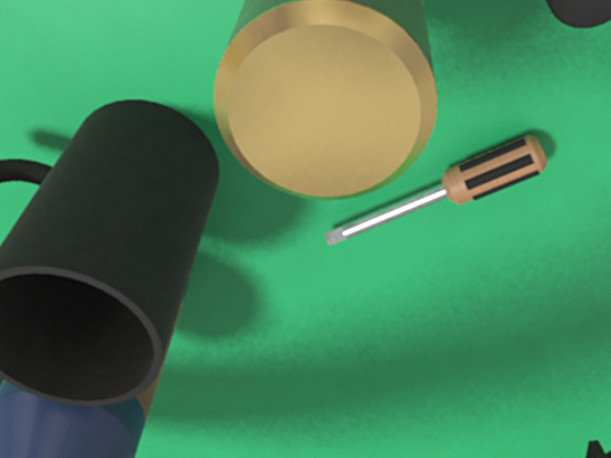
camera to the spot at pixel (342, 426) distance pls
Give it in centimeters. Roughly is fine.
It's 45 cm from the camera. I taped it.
45 cm.
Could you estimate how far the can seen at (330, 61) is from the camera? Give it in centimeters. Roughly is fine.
The camera is 16 cm from the can seen at (330, 61).
